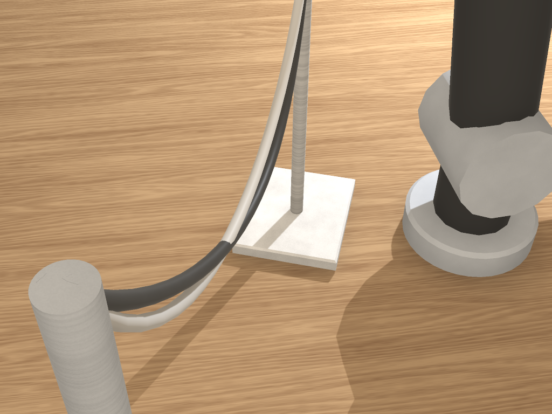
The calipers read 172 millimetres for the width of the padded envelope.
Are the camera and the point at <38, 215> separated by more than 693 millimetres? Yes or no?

yes

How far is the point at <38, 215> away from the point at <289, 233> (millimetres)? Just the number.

274

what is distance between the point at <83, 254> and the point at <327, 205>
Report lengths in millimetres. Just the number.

260

